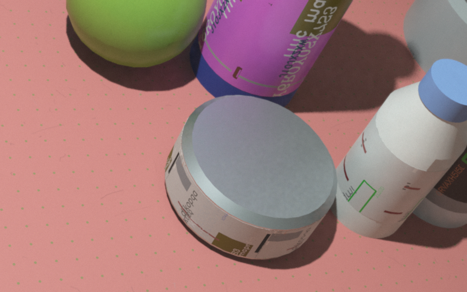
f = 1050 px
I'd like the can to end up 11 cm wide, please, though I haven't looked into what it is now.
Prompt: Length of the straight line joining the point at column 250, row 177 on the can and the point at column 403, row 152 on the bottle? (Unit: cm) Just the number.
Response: 7.7

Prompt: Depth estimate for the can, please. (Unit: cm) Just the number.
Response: 51.6

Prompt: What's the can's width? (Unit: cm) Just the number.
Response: 8.3

